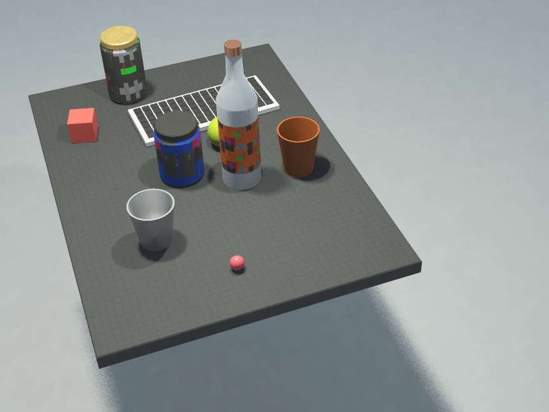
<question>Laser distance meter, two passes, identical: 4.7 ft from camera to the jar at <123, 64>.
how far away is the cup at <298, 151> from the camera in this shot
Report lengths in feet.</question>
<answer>The depth is 4.2 ft.</answer>
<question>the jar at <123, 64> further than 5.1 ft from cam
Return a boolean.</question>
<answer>False</answer>
